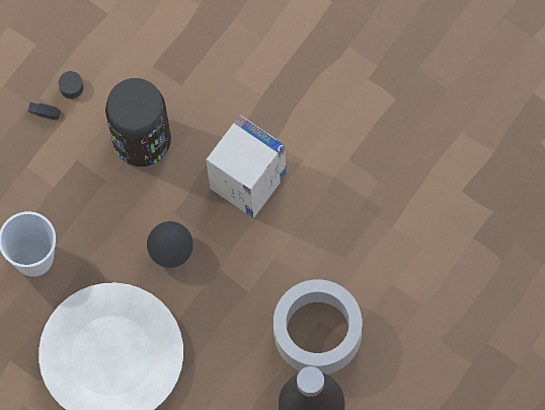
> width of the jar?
0.2 ft
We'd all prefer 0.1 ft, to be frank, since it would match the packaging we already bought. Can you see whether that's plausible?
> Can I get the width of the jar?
0.2 ft
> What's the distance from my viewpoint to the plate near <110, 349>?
11.8 ft
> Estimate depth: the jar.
11.6 ft
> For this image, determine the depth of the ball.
11.8 ft
